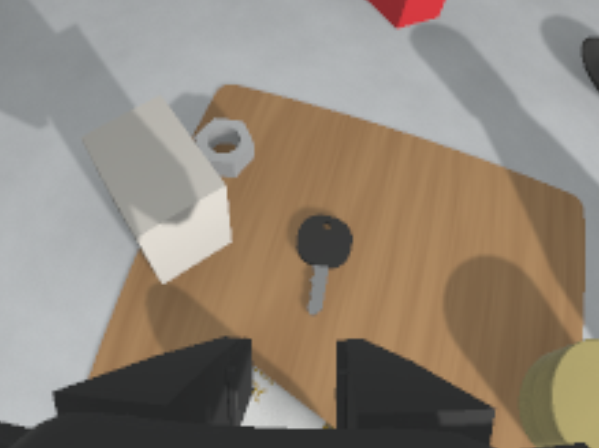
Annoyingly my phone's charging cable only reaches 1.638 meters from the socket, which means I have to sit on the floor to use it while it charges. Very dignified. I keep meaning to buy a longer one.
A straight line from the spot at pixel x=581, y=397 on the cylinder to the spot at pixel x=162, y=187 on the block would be 0.193 meters long.
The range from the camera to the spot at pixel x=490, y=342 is 0.203 meters.
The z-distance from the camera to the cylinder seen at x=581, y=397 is 0.165 meters.
